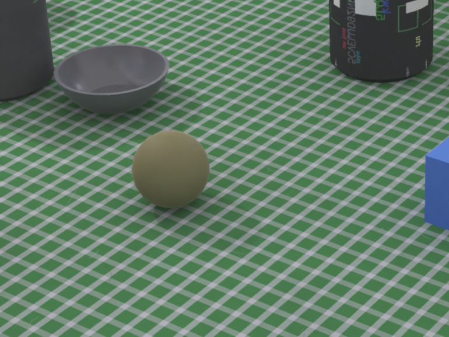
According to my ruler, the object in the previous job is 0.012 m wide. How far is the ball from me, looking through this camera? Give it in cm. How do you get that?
Physical span ≈ 5.4 cm
Edge pixels: (132, 169), (209, 169)
Span in the image = 209 − 132 = 77 px
Focal length ≈ 1410 px
Depth = focal length × physical span / span in the image = 1410 × 5.4 / 77 = 98.9 cm
